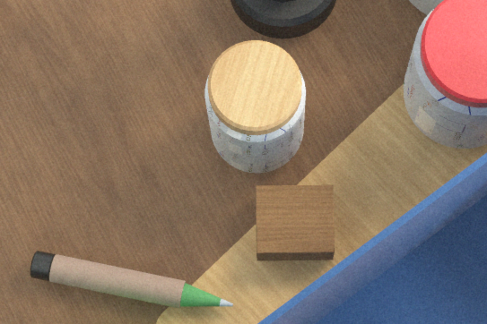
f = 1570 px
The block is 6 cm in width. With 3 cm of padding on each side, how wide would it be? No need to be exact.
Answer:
12 cm
